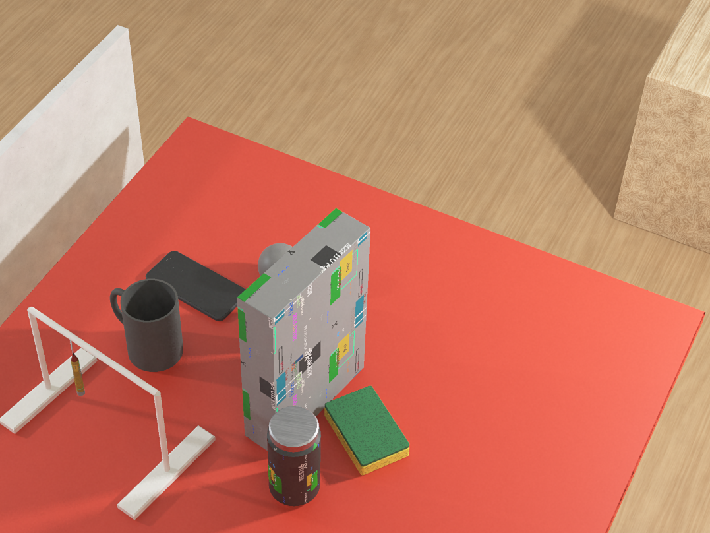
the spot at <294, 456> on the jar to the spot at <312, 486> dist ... 9 cm
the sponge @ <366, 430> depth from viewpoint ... 190 cm
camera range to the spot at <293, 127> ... 347 cm
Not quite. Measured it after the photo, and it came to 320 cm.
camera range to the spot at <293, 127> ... 320 cm
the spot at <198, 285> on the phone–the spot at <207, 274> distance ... 2 cm
